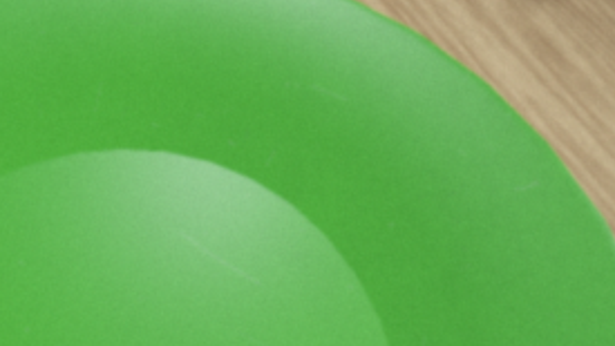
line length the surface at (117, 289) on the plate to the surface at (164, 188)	3.1 centimetres.
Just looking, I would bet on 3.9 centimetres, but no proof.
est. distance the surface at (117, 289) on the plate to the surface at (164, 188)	3.1 centimetres.
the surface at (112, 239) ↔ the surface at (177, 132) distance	3.6 centimetres.
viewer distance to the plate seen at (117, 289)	16.7 centimetres.
